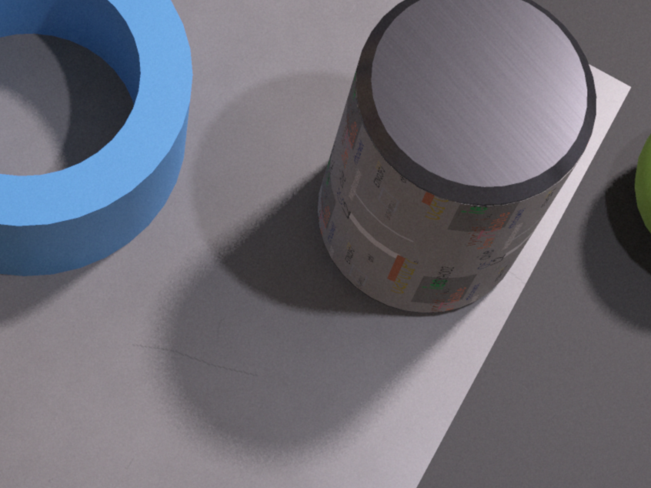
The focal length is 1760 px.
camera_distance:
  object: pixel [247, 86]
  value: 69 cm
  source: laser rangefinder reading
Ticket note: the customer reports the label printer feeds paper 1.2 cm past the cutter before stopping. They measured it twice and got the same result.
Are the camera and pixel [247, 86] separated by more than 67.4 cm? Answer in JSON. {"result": true}
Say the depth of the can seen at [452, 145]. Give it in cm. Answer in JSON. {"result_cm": 56}
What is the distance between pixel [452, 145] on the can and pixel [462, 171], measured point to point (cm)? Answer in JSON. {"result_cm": 0.9}
